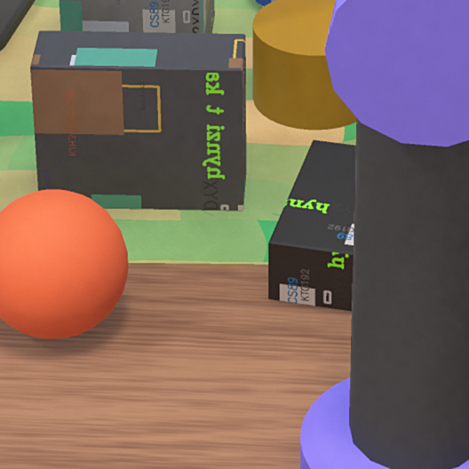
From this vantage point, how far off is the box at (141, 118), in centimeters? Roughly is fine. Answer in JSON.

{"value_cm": 90}

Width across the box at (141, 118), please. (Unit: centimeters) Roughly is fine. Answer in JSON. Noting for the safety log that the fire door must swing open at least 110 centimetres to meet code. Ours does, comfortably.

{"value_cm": 9}

